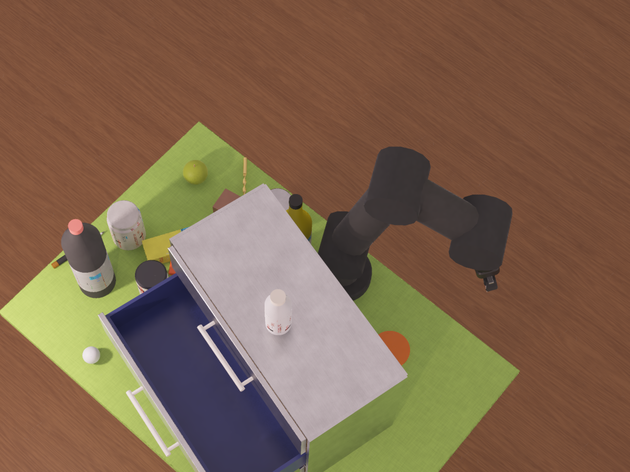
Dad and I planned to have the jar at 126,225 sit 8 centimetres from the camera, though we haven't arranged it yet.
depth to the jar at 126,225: 262 centimetres
